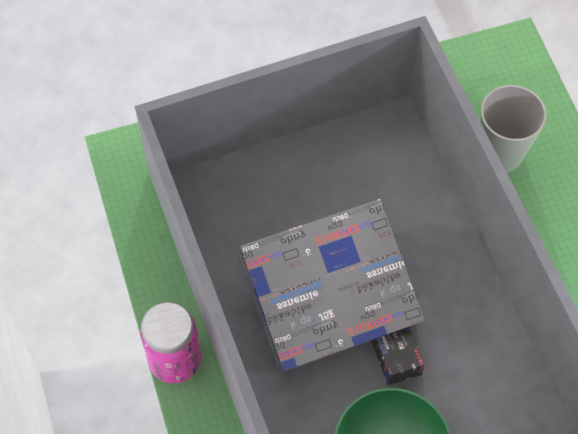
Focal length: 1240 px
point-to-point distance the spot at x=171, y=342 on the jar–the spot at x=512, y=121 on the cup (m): 0.58
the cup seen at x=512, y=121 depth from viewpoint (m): 1.72
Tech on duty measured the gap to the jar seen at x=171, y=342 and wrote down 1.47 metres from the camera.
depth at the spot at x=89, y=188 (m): 2.62
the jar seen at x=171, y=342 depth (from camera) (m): 1.47
